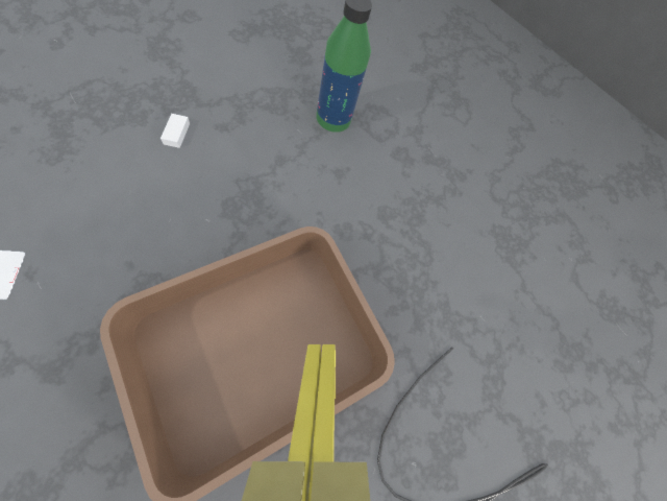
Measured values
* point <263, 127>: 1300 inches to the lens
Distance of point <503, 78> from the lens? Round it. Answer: about 24 inches
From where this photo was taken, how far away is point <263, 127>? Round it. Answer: It looks closer to 19 inches, so I'd double-check that 1300 inches.
